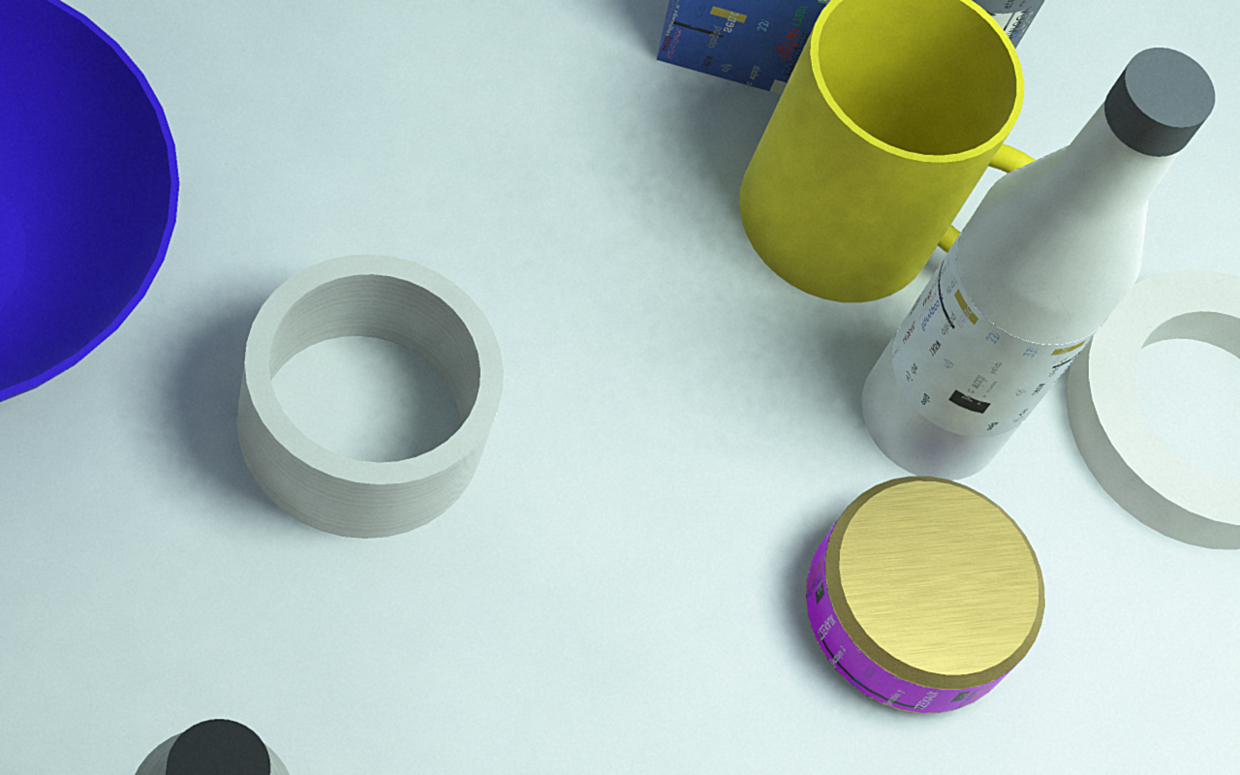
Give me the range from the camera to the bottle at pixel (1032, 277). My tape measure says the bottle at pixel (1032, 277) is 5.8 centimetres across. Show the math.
Real size ≈ 5.8 cm (given)
Endpoints: (977, 208), (1109, 313)
Size in pixels = √((1109 - 977)² + (313 - 208)²) = 169 px
Focal length ≈ 2310 px
Depth = focal length × real size / size in pixels = 2310 × 5.8 / 169 = 79.3 cm
